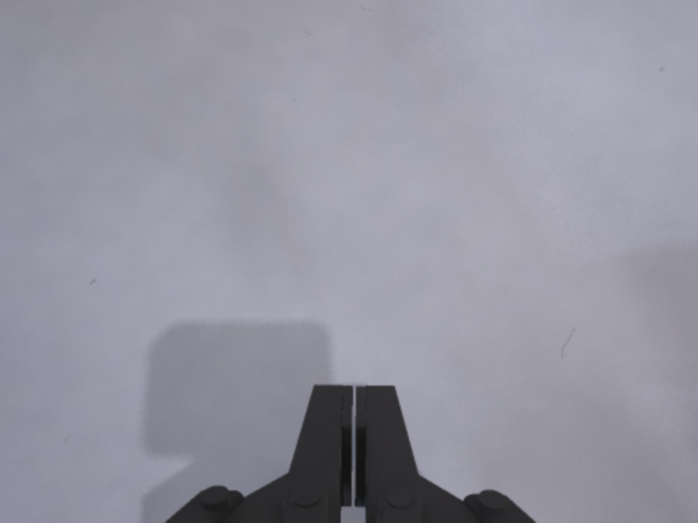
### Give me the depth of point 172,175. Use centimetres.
20.1 cm.

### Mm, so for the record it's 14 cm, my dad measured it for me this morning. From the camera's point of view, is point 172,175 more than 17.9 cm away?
no

